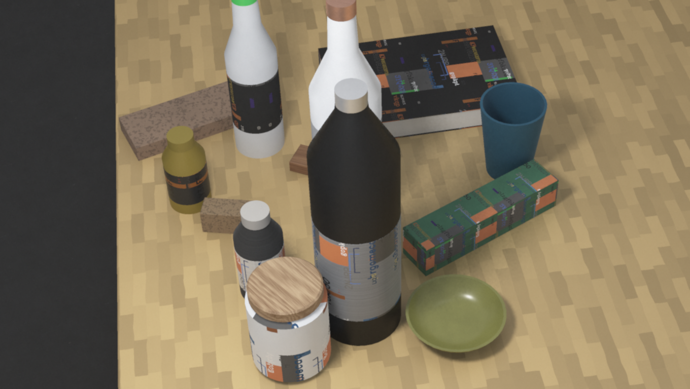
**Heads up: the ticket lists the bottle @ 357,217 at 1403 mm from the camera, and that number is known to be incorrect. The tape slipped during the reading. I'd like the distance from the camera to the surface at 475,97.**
~1539 mm

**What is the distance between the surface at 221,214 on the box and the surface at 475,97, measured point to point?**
~354 mm

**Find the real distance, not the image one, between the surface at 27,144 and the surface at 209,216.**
~1226 mm

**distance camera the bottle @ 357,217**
~1176 mm

